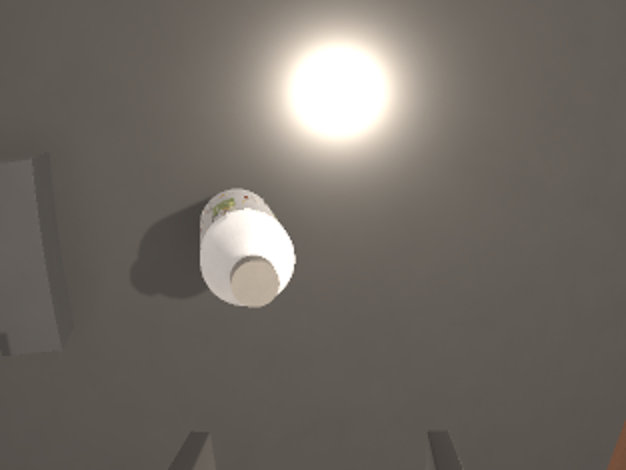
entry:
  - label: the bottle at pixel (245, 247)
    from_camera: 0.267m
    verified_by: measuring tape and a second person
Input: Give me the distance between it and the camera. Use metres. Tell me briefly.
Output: 0.267m, going by the figure you gave.
